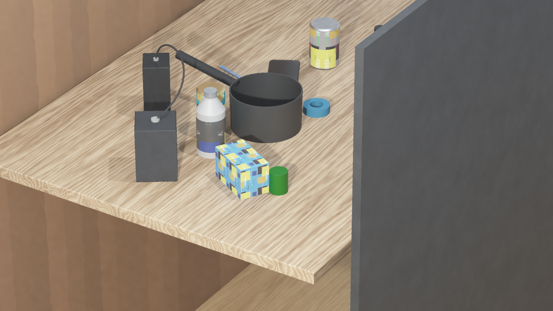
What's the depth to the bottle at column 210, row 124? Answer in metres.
4.97
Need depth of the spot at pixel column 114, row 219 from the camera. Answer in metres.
5.66
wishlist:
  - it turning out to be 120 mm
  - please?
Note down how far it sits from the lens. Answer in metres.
5.66
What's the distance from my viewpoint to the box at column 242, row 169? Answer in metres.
4.83
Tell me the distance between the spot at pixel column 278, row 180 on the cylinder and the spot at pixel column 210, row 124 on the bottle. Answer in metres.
0.23
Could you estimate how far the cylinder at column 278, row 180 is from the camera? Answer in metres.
4.86
